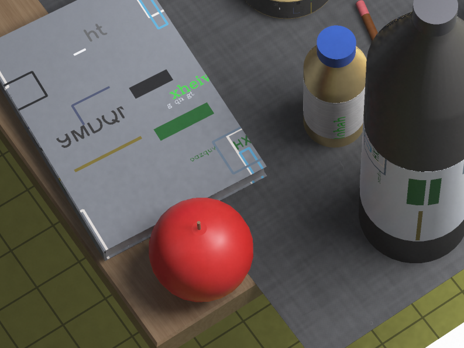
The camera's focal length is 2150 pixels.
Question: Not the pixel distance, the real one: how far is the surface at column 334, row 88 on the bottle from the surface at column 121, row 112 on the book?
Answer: around 0.19m

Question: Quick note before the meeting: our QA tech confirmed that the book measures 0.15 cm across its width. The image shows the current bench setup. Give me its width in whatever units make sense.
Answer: It looks closer to 0.15m, so I'd double-check that 0.15 cm.

